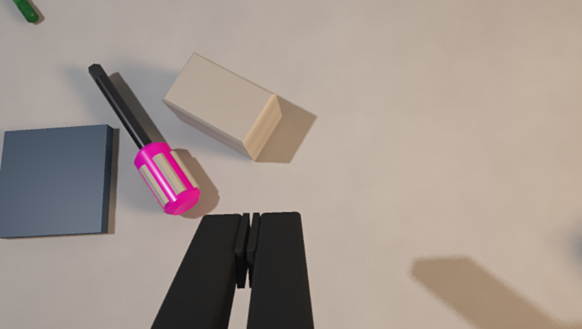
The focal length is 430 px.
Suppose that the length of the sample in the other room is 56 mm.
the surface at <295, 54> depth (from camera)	271 mm
